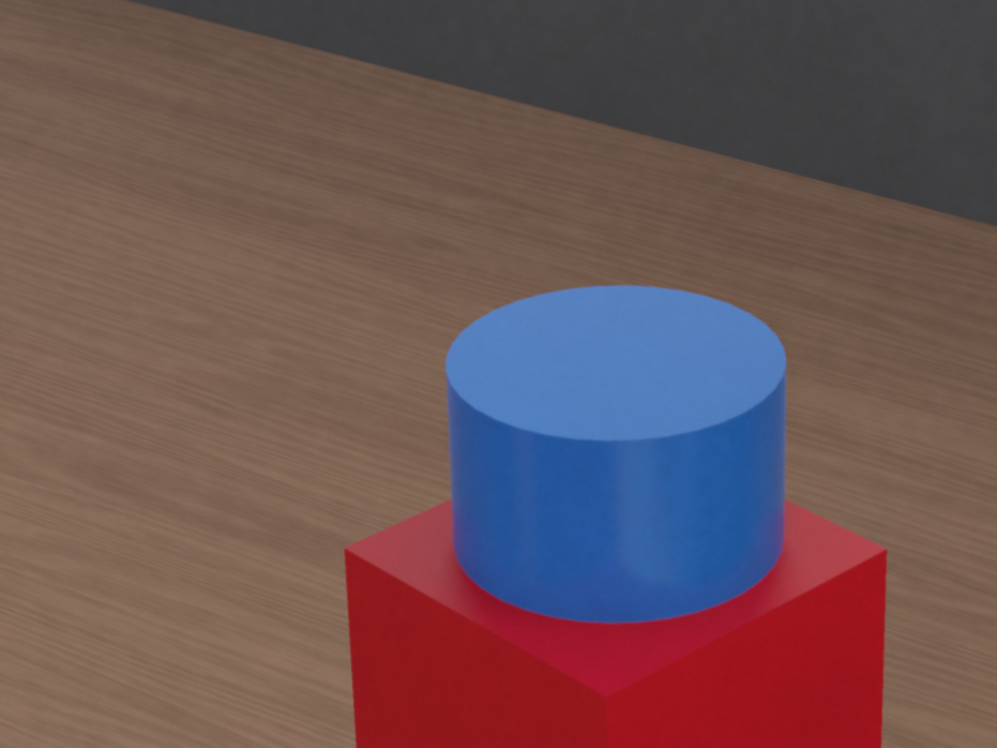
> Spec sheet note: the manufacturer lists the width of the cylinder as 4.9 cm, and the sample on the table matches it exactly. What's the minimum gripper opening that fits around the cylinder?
4.9 cm
